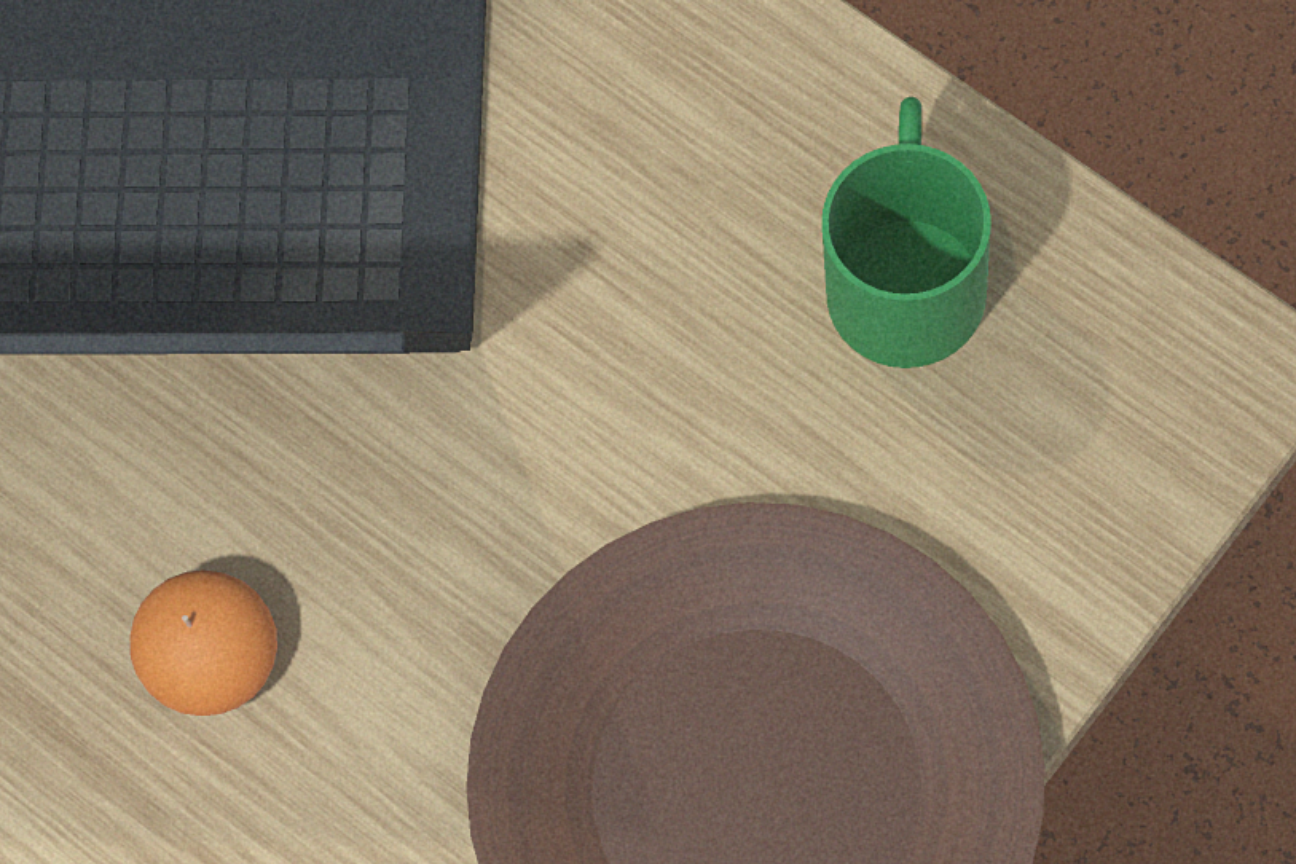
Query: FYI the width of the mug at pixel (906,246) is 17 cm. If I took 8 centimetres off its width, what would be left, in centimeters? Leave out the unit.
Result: 9
